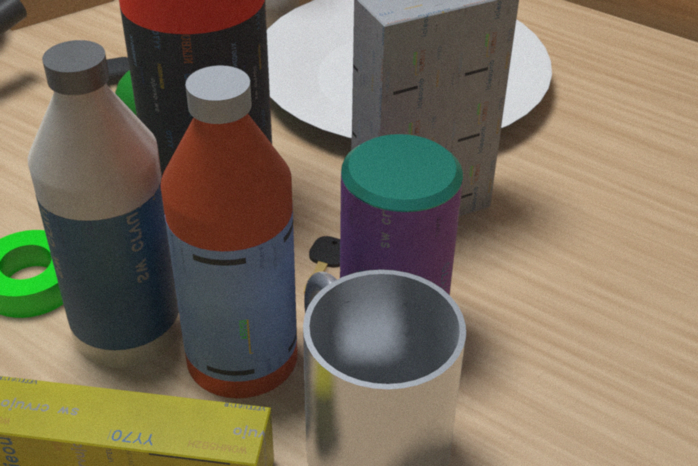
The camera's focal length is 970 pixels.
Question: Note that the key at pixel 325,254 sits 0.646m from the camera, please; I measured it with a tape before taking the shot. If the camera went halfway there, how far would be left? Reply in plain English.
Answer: That comes to 0.323m.

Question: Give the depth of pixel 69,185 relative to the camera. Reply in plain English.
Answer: Along the camera's viewing axis, pixel 69,185 is 0.486m out.

